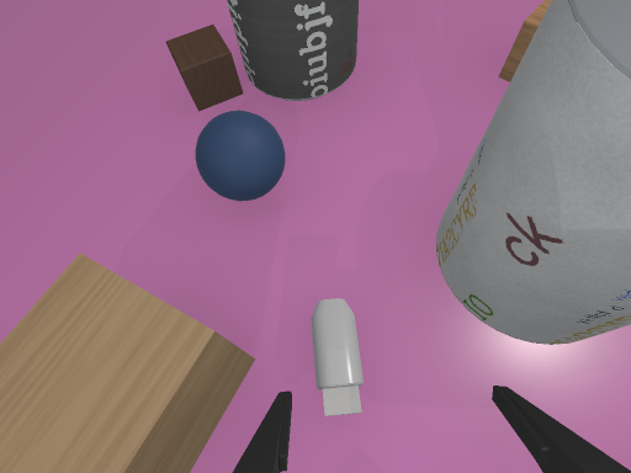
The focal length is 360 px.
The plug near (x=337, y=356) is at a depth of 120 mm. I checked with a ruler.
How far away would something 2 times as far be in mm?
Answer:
That comes to 240 mm.
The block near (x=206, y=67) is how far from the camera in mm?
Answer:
Depth: 174 mm.
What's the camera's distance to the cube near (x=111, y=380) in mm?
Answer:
The camera is 86 mm from the cube near (x=111, y=380).
